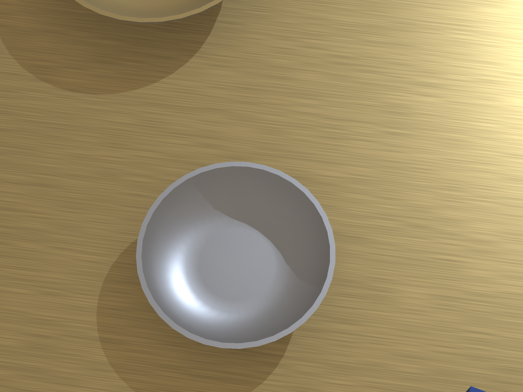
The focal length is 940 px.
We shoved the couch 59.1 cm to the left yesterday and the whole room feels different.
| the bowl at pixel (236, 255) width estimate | 11 cm |
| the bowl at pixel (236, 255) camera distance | 54.3 cm |
